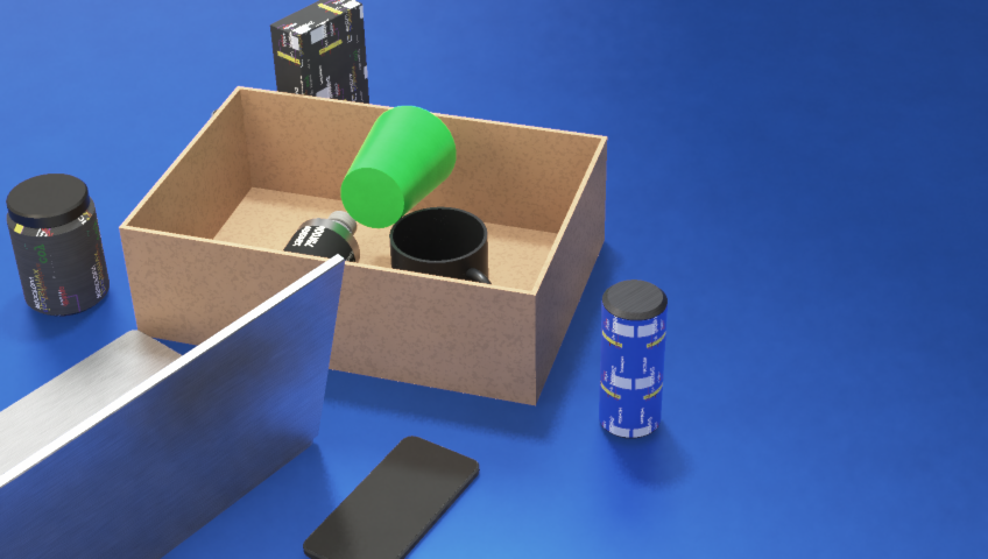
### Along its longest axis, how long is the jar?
0.13 meters

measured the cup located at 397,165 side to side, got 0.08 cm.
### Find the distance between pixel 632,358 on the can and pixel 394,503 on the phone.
0.22 meters

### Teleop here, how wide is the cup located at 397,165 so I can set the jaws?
Roughly 0.08 meters. The 0.08 cm figure must have the wrong number or unit.

